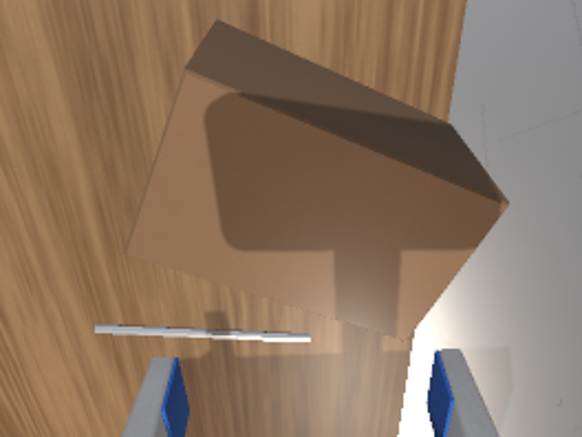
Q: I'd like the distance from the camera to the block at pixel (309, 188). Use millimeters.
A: 97
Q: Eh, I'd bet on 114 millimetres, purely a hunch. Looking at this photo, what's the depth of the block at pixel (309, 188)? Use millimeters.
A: 97
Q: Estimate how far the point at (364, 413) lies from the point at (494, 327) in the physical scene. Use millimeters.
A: 66
